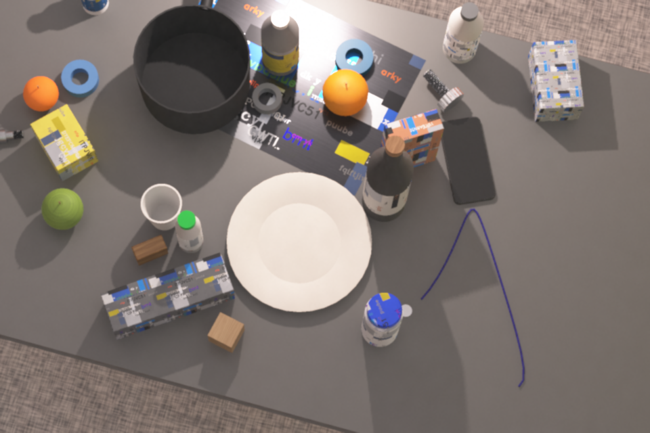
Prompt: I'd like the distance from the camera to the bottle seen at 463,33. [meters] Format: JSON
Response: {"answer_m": 2.79}

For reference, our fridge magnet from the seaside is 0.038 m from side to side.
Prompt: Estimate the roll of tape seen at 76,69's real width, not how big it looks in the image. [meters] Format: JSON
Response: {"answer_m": 0.06}

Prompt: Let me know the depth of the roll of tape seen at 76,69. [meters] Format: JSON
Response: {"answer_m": 2.87}

